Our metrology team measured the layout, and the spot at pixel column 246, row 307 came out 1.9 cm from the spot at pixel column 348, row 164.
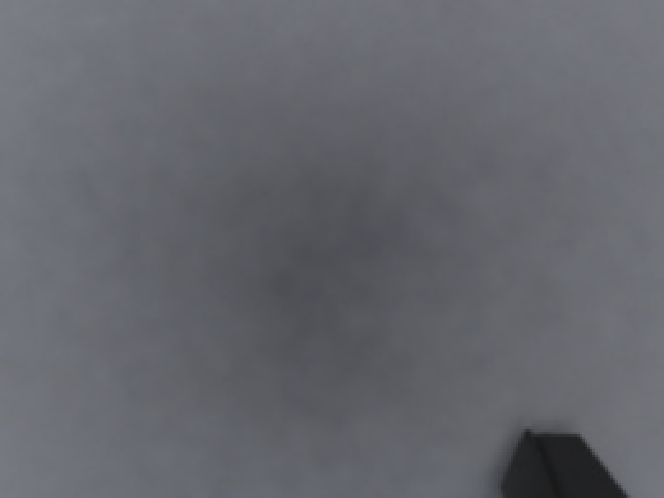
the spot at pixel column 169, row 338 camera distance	7 cm
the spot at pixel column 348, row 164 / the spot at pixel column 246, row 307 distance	1.9 cm
